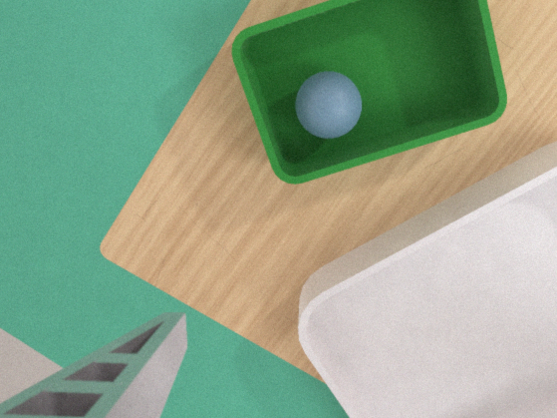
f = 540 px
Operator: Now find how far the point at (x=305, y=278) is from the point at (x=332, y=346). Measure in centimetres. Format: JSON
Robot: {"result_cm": 6.2}
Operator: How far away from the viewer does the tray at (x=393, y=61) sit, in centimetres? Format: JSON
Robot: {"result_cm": 35.9}
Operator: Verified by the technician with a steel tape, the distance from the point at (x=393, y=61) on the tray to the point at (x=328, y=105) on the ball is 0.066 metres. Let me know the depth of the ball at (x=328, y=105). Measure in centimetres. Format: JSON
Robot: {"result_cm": 32.8}
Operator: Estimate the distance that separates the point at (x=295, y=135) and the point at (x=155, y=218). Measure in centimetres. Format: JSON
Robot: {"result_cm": 12}
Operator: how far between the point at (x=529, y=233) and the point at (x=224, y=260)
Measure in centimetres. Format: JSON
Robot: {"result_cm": 22.9}
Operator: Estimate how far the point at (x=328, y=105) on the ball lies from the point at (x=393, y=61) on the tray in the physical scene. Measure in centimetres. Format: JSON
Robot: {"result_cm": 6.6}
